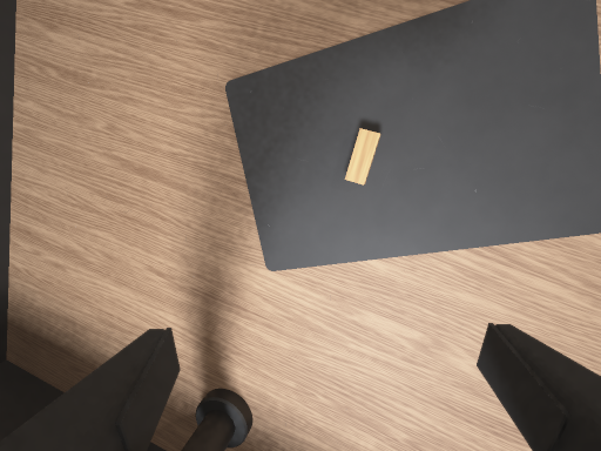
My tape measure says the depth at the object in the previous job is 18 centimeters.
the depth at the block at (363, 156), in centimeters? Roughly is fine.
about 35 centimeters
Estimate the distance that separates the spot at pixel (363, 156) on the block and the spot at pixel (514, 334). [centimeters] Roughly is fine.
about 28 centimeters
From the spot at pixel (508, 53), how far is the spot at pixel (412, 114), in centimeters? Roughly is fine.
about 10 centimeters
